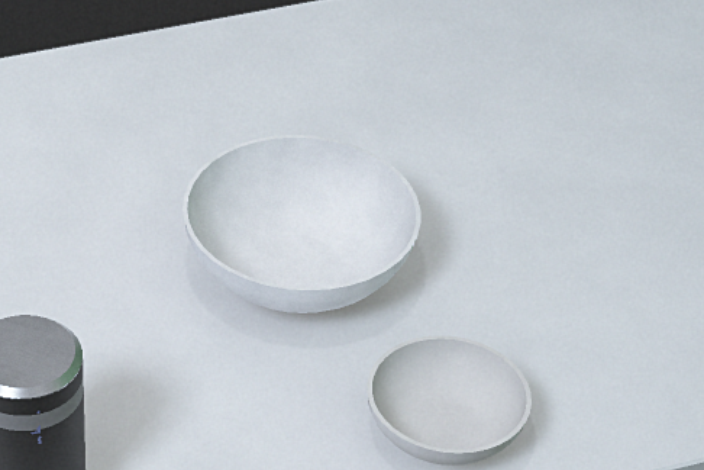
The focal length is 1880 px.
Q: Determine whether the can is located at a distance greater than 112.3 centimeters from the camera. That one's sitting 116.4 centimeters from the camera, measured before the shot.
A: yes
